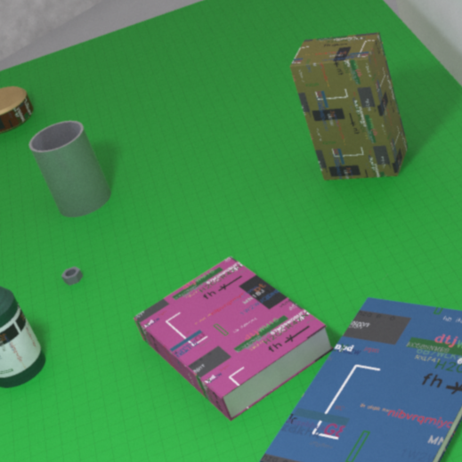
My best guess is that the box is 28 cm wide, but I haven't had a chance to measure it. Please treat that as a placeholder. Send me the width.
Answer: 10 cm
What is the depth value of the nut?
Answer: 129 cm
